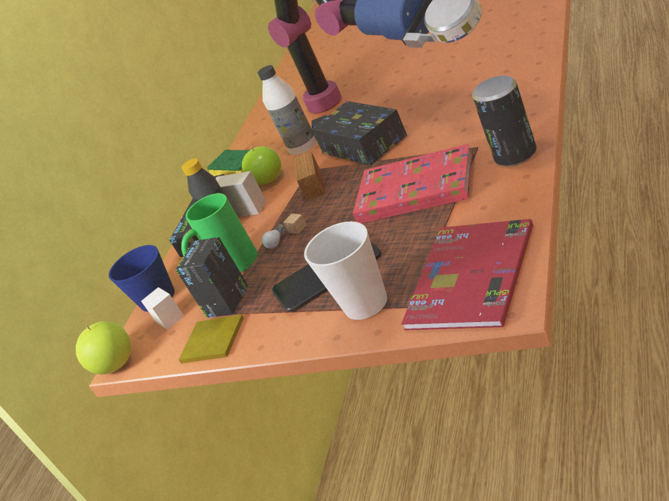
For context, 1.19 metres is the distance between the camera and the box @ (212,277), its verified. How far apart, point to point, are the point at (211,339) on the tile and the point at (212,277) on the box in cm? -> About 8.7 cm
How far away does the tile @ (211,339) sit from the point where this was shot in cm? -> About 118.9 cm
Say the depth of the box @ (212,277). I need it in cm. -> 119 cm
